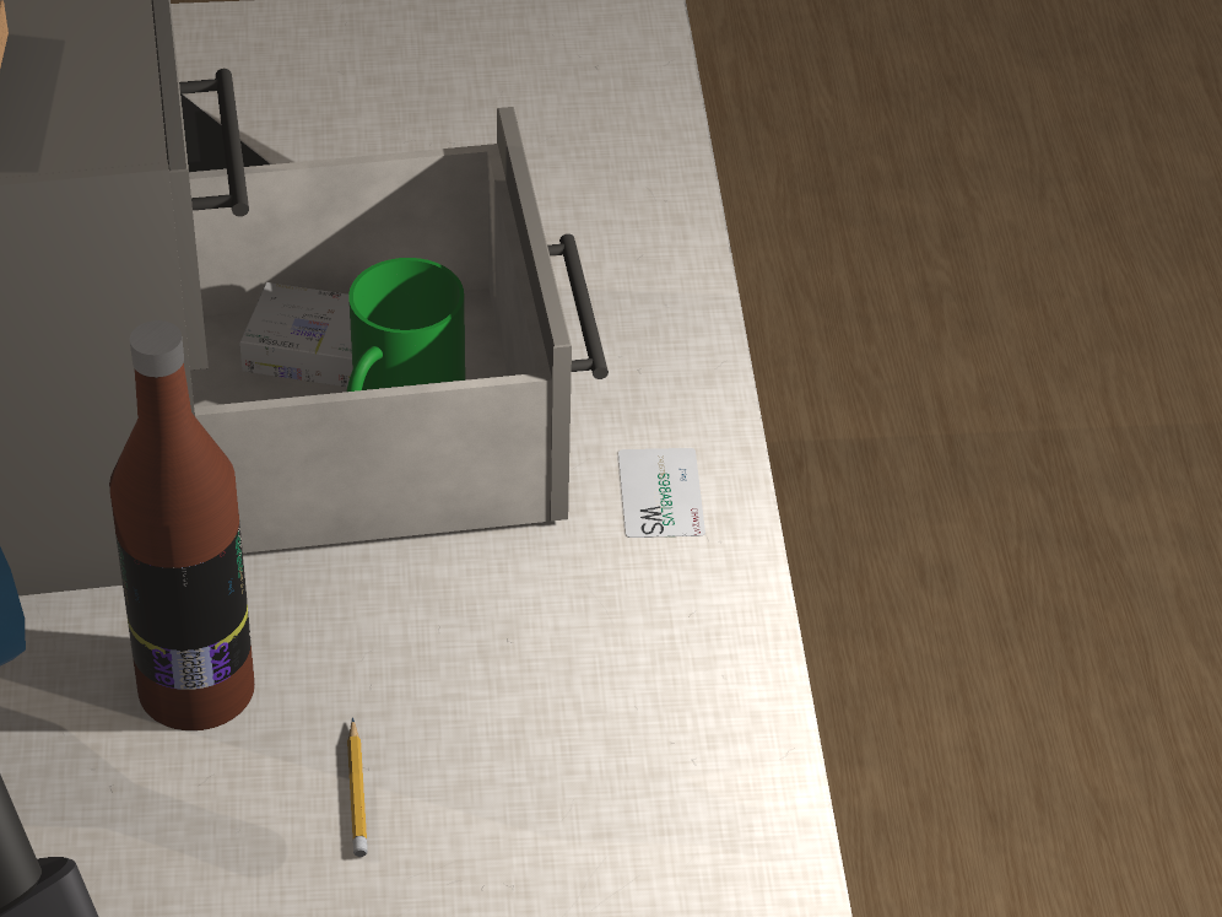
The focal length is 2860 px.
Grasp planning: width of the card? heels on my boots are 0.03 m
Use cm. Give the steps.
Distance ~ 197.3 cm
Endpoints: (622, 496), (700, 489)
Apparent size = sqrt((700 - 622)**2 + (496 - 489)**2) = 78 px
Physical size = distance * apparent size / focal length = 197.3 * 78 / 2860 = 5.4 cm
